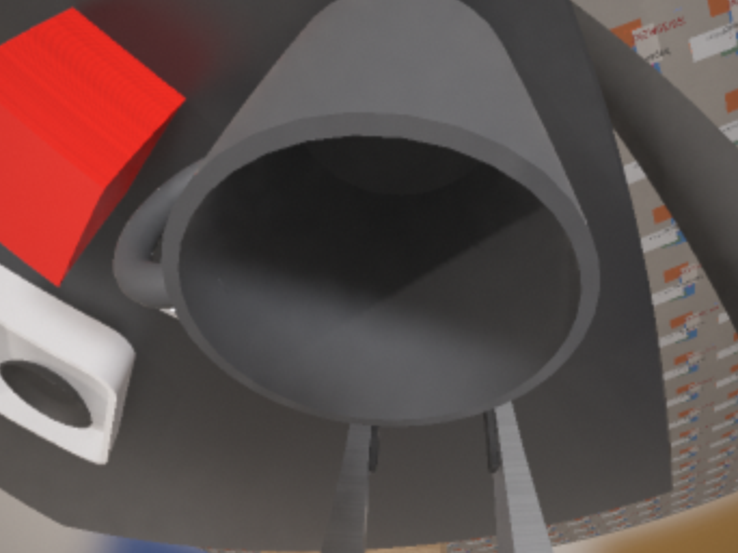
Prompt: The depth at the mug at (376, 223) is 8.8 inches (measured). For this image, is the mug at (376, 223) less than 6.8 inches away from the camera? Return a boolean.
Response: False

